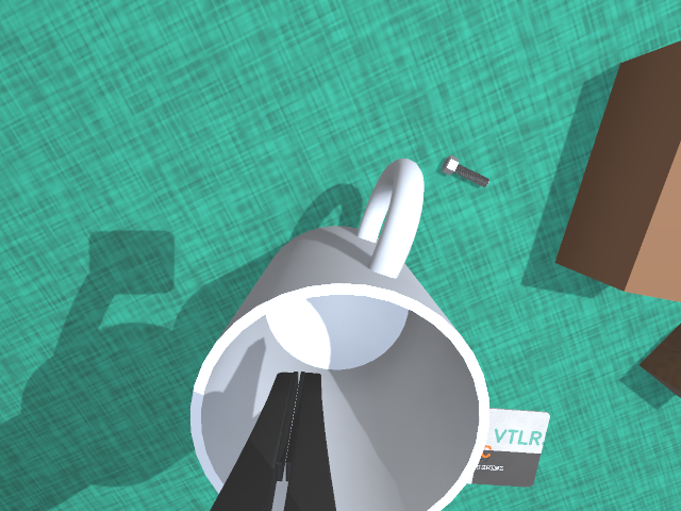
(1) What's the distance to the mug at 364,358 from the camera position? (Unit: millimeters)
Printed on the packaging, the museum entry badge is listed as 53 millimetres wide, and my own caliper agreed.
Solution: 210
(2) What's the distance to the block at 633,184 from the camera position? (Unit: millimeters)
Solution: 161
